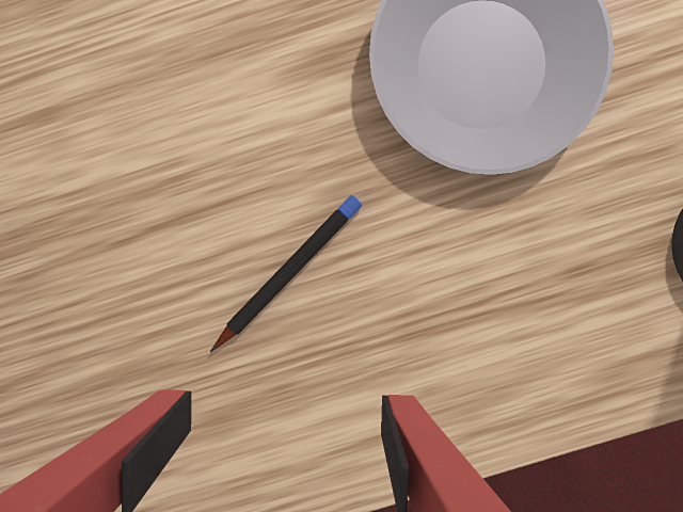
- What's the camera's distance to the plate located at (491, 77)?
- 0.288 metres
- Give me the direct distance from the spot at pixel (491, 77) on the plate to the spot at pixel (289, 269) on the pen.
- 0.183 metres
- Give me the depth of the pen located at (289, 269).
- 0.287 metres
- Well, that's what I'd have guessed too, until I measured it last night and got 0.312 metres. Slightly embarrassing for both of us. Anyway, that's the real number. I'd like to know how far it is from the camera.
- 0.312 metres
